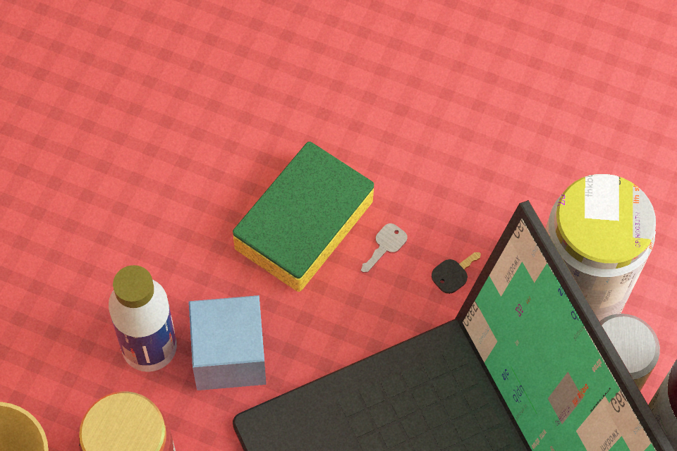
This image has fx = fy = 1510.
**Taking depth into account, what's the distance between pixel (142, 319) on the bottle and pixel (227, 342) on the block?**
Estimated: 7.8 cm.

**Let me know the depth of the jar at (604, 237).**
I'd estimate 114.5 cm.

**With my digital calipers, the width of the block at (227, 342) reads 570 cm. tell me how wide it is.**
It looks closer to 5.6 cm, so I'd double-check that 570 cm.

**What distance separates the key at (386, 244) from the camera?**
The camera is 130.4 cm from the key at (386, 244).

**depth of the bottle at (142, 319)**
The depth is 116.3 cm.

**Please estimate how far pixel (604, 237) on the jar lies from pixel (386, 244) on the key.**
Straight line: 22.5 cm.

